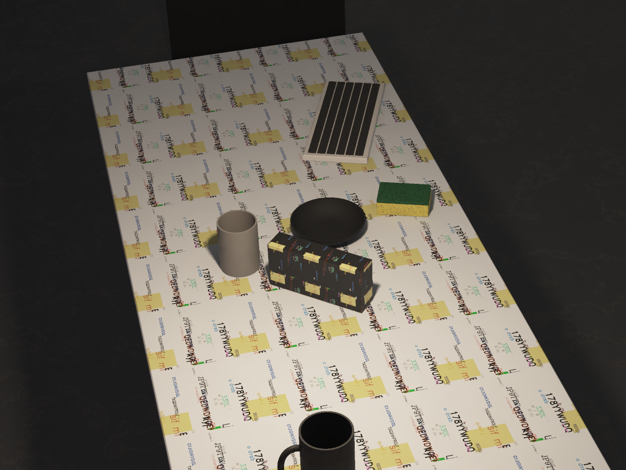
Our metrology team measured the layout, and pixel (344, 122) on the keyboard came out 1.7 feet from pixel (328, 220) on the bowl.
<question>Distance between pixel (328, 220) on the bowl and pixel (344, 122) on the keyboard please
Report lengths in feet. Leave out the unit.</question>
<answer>1.7</answer>
